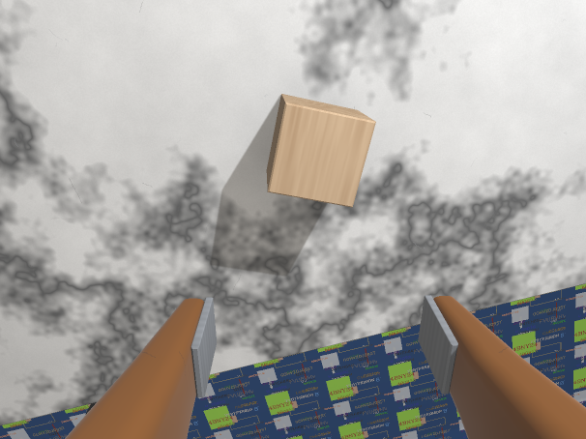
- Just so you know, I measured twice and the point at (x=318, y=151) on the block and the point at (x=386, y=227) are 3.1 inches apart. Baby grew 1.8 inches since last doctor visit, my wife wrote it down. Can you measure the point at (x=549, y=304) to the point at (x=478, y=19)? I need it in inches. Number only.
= 38.6
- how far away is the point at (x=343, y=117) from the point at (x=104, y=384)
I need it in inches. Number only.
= 8.6
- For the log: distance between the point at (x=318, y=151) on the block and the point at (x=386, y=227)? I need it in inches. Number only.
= 3.1
